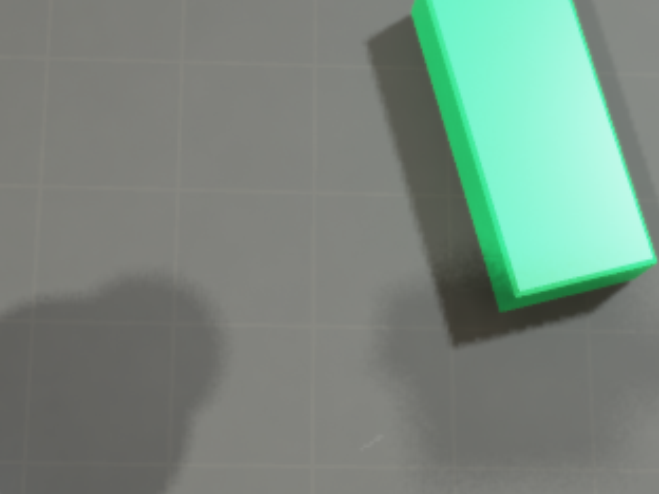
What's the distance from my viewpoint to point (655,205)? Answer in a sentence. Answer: The z-distance from the camera to point (655,205) is 272 millimeters.
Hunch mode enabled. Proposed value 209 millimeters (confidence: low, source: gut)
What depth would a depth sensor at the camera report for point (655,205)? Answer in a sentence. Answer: The camera is separated from point (655,205) by 272 millimeters.
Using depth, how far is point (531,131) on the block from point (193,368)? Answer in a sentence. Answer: As the crow flies, point (531,131) on the block to point (193,368) is 84 millimeters.
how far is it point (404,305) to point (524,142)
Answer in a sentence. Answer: The segment joining point (404,305) and point (524,142) has a length of 41 millimeters.
